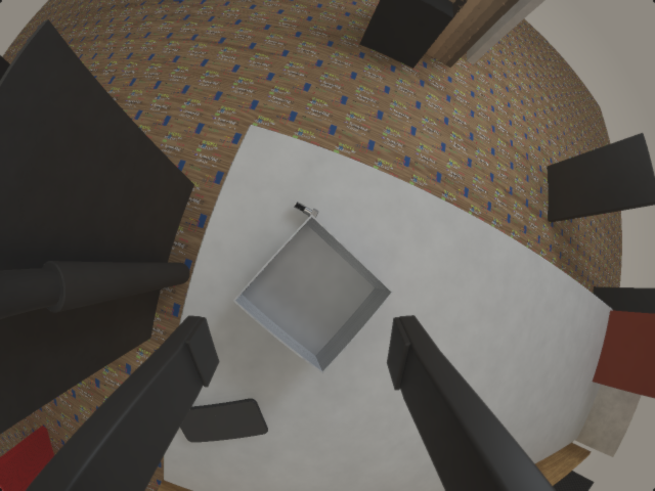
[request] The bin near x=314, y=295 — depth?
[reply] around 34.9 cm
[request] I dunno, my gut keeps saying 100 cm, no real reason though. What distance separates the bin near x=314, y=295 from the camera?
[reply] around 34.9 cm
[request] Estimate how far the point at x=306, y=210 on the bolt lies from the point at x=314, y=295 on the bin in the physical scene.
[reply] around 11.8 cm
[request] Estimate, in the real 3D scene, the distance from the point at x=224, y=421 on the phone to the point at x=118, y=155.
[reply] around 59.8 cm
